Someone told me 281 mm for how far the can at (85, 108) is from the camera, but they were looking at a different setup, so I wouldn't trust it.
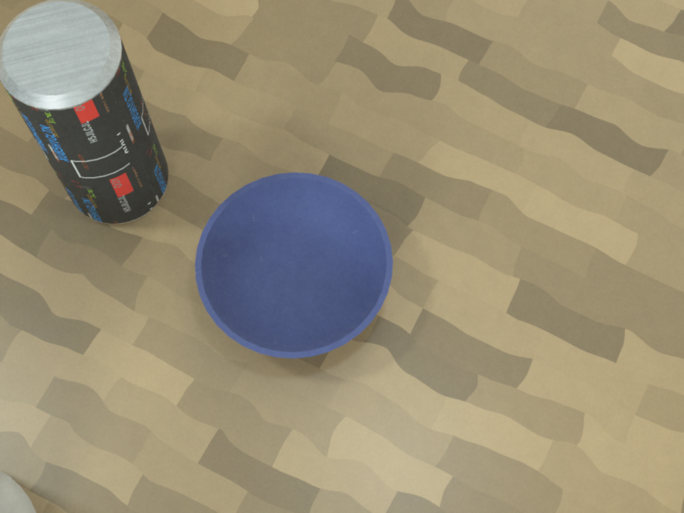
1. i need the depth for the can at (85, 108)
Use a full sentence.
The can at (85, 108) sits 474 mm from the camera.
